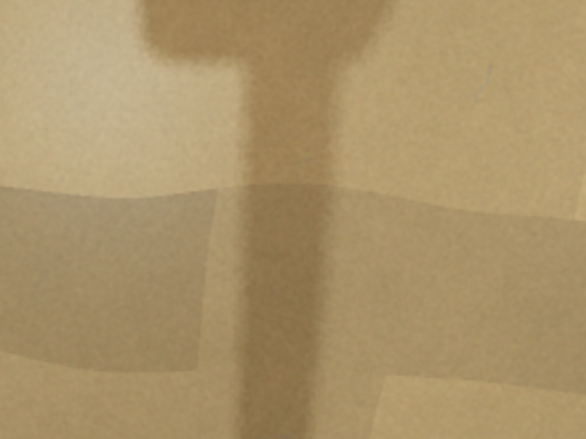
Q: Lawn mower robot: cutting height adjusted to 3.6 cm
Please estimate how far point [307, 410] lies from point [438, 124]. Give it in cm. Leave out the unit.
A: 6.6
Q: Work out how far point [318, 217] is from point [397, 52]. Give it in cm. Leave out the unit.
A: 3.3
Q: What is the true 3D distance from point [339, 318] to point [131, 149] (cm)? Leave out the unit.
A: 5.7
